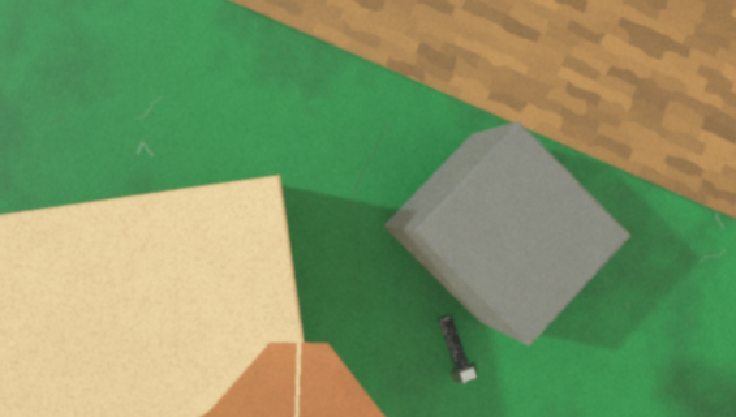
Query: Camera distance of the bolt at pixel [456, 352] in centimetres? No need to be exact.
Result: 29 cm
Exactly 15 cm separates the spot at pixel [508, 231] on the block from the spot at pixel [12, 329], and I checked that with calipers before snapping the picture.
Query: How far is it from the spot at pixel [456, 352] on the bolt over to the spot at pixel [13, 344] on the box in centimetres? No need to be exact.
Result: 16 cm
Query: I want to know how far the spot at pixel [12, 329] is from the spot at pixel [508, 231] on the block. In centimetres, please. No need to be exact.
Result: 15 cm
